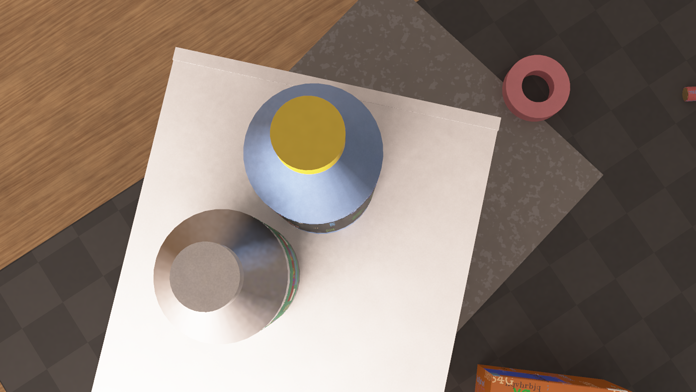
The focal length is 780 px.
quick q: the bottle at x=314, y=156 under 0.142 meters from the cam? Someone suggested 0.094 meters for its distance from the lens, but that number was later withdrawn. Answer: no
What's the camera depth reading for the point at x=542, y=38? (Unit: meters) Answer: Depth: 0.794 meters.
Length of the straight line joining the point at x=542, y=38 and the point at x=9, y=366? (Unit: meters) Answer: Estimated: 0.62 meters.
